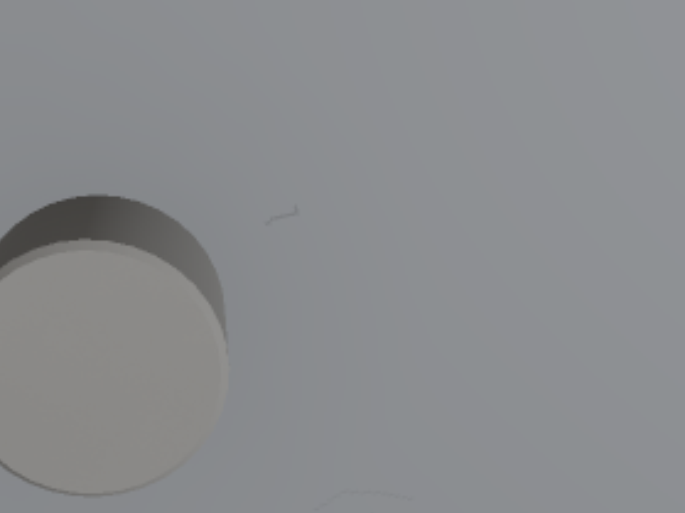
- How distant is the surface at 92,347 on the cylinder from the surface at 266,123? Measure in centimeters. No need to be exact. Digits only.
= 5
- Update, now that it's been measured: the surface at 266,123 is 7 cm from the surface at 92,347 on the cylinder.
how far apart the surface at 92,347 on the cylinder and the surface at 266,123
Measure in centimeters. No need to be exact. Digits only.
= 7
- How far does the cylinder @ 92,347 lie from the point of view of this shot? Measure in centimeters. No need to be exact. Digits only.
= 29
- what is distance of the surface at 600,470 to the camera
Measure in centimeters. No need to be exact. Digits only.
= 36
